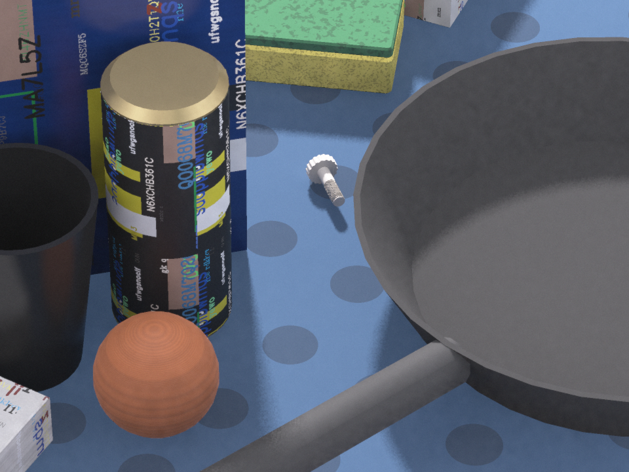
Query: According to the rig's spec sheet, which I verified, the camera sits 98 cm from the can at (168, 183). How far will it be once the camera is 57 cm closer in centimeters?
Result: That would be 41 cm.
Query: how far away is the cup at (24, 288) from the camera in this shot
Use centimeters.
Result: That's 97.6 cm.
